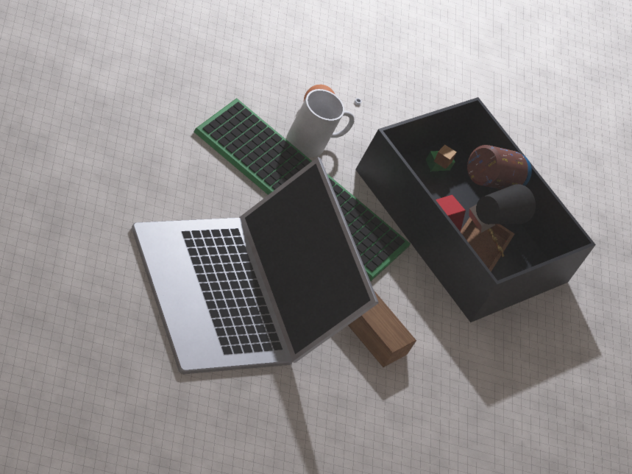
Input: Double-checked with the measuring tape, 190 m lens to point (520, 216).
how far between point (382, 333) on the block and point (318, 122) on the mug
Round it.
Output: about 0.4 m
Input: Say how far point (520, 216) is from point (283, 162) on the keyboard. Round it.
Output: about 0.5 m
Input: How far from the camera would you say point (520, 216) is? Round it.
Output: I think there's been a mix-up: it looks like 3.6 m, not 190 m.
